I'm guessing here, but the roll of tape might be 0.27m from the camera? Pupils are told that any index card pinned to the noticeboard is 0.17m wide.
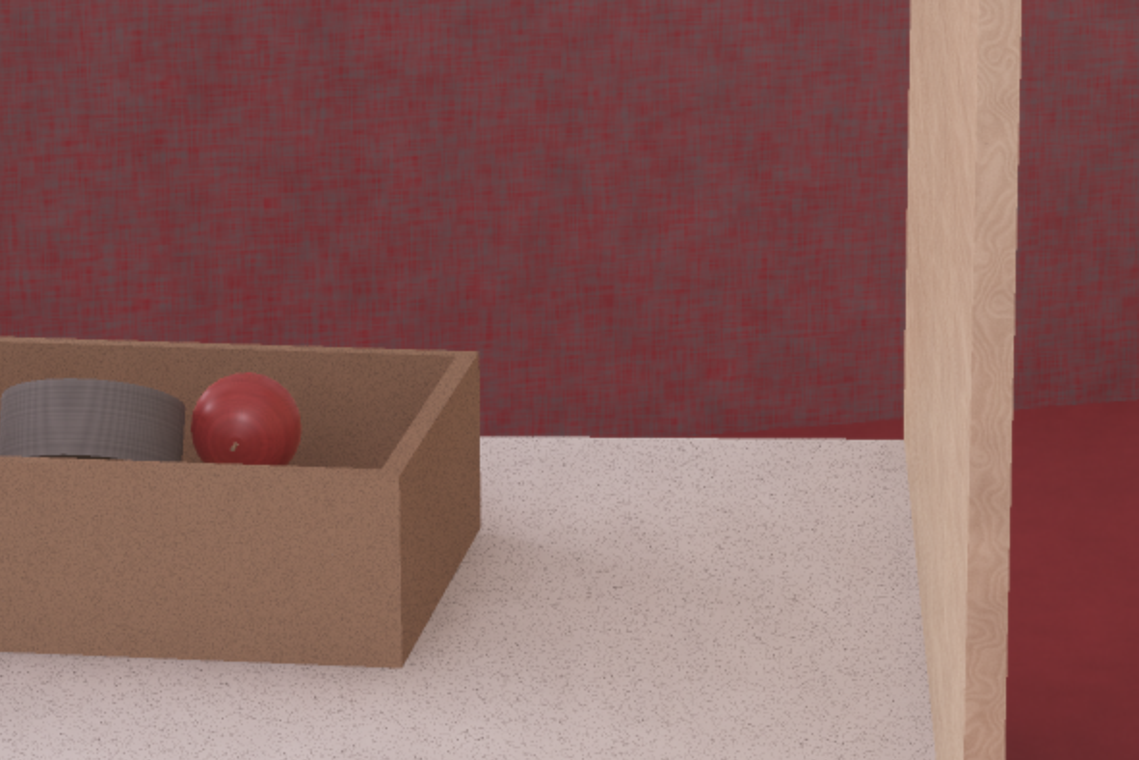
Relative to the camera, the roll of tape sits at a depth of 2.84m.
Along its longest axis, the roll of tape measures 0.11m.
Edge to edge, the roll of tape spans 0.05m.
